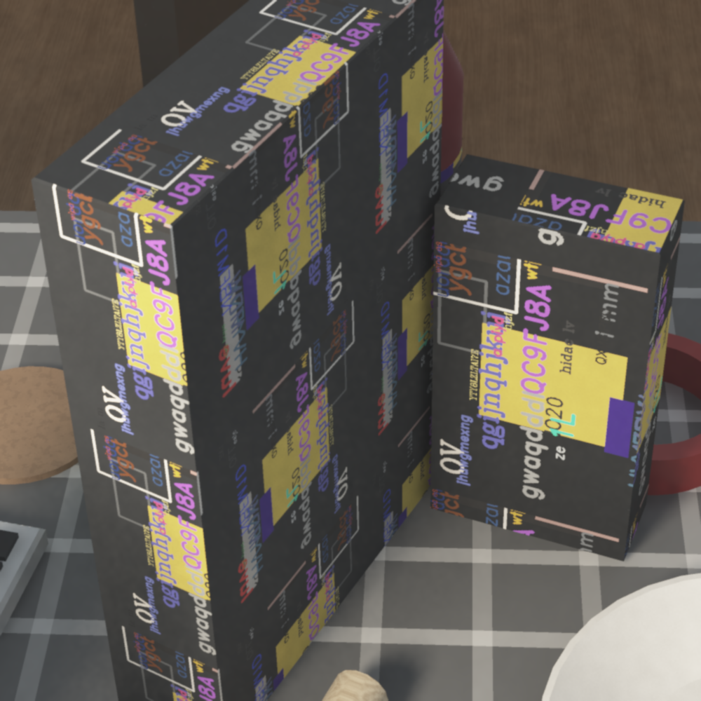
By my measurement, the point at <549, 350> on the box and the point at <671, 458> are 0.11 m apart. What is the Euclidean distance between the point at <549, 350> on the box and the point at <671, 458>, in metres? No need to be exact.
0.11 m
